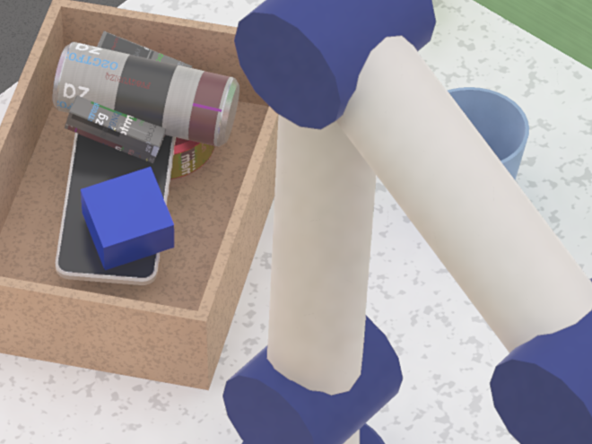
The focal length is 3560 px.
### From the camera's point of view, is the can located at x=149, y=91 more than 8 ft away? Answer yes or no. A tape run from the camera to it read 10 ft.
Yes.

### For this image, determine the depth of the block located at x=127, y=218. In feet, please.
10

